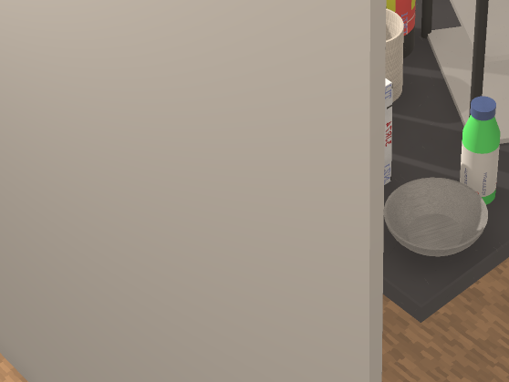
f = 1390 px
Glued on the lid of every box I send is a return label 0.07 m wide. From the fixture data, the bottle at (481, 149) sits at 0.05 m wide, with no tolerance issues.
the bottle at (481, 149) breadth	0.05 m.
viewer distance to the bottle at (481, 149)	1.91 m.
